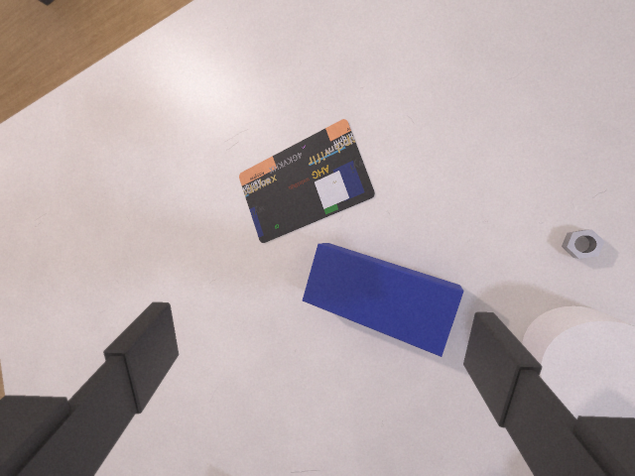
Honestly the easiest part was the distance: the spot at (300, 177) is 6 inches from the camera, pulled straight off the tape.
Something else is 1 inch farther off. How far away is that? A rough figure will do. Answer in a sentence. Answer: Going by the figure you gave, it's 7 inches.
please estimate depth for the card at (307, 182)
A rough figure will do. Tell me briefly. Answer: 6 inches from the camera.
